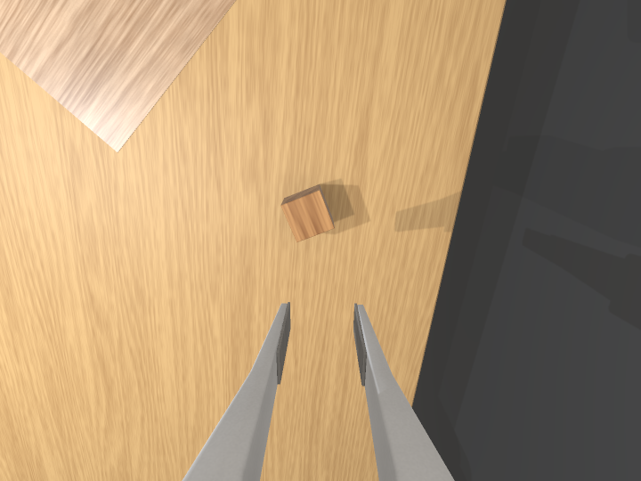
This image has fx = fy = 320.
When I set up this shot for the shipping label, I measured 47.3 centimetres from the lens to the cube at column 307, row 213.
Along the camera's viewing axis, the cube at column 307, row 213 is 47.3 centimetres out.
